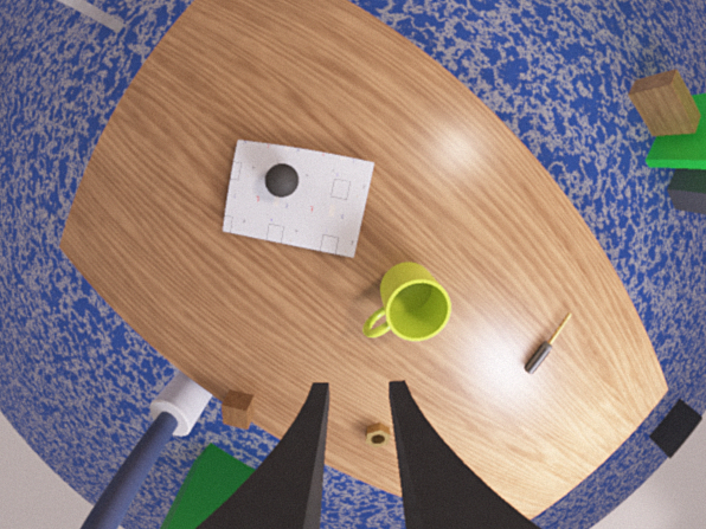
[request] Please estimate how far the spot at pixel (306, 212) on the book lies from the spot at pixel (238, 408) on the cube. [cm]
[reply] approx 31.1 cm
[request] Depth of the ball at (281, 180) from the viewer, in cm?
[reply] It's roughly 31.6 cm from the lens.
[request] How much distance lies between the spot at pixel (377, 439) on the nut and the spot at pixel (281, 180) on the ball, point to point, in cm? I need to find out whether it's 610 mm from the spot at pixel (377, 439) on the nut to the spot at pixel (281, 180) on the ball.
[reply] Close to 43 cm.
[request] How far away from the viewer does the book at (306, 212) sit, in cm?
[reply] It's 36.3 cm away.
